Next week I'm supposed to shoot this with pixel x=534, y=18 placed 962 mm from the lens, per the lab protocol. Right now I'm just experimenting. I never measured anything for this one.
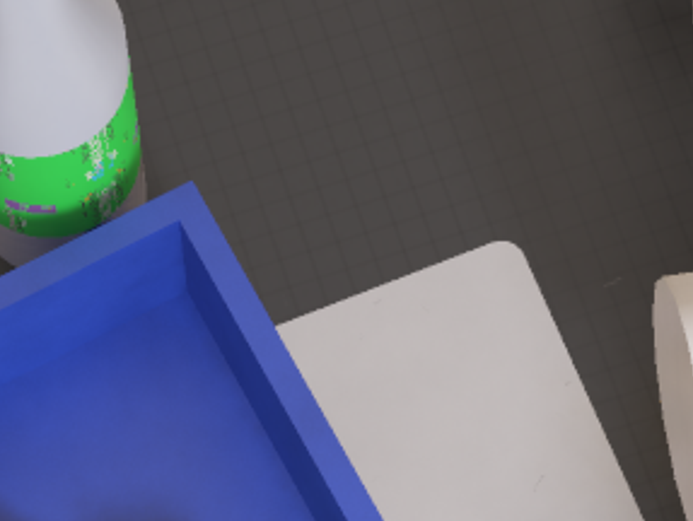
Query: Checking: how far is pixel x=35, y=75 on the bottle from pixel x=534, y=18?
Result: around 244 mm
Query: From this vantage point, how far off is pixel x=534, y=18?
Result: around 1280 mm
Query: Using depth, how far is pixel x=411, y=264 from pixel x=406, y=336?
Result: around 26 mm
